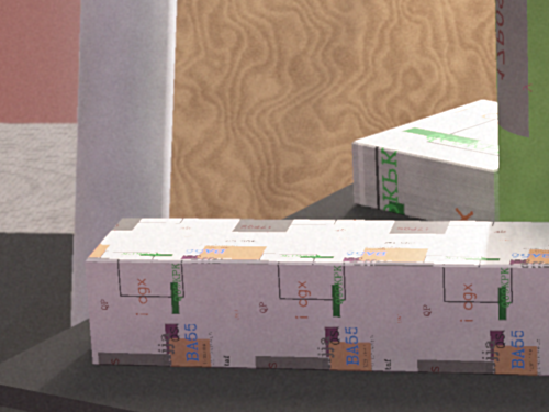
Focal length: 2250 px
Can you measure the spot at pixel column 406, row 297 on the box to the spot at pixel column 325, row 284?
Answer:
roughly 0.026 m
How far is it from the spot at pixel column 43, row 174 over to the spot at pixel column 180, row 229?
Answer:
roughly 4.526 m
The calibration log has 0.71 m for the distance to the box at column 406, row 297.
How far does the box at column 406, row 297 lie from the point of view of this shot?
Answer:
0.71 m
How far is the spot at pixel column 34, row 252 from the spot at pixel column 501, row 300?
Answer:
roughly 2.475 m
